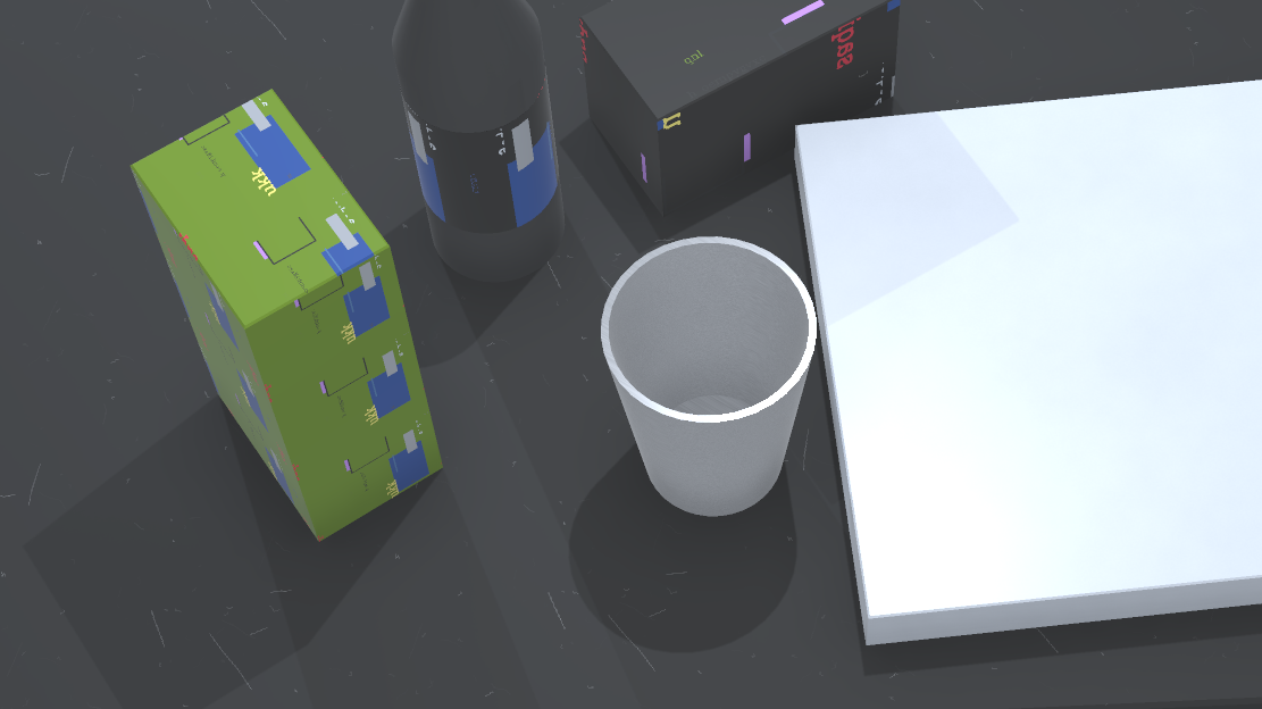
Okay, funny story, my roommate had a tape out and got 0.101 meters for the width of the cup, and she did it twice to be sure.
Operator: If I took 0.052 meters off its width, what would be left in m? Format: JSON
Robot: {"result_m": 0.049}
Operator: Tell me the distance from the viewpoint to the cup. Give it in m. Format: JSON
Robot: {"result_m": 1.371}
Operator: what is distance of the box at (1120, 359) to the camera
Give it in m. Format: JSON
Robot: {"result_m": 1.368}
